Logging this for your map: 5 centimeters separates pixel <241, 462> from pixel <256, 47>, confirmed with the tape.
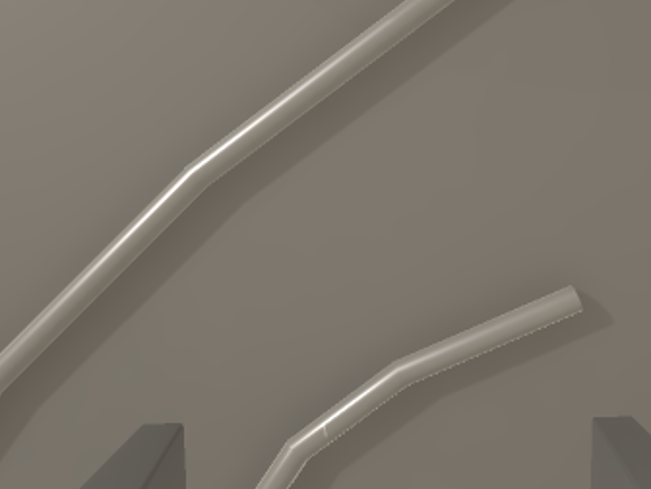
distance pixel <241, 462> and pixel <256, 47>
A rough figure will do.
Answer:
5 centimeters.
